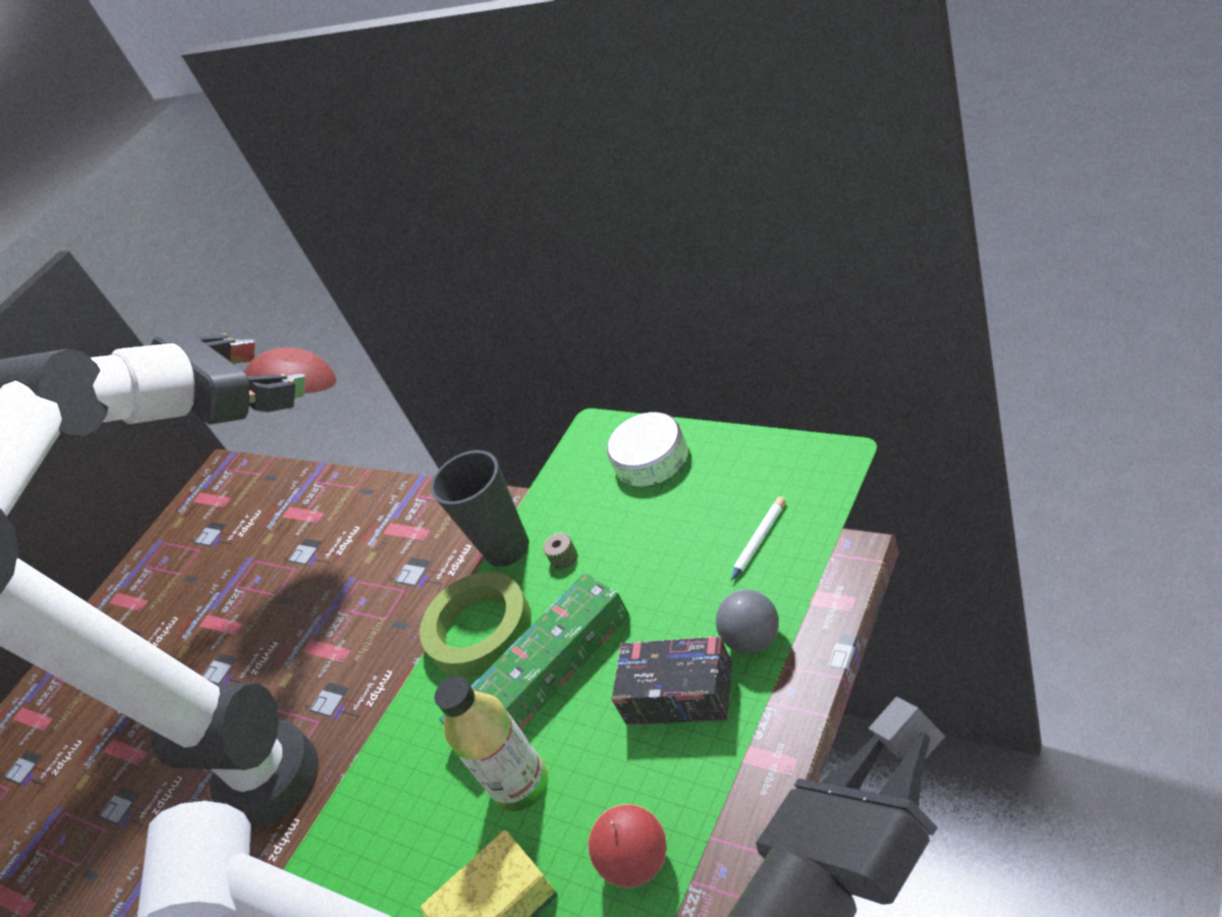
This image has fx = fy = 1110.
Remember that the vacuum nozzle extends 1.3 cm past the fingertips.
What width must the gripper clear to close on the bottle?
It measures about 5.2 cm.

